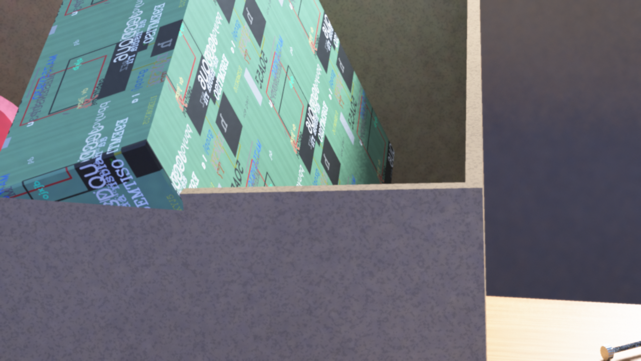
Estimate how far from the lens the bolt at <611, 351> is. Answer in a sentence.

I'd estimate 80.2 centimeters.

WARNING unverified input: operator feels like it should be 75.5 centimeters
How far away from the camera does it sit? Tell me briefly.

About 80.2 centimeters from the camera.

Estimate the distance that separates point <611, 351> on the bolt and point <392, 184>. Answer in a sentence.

It comes to 30.2 centimeters.

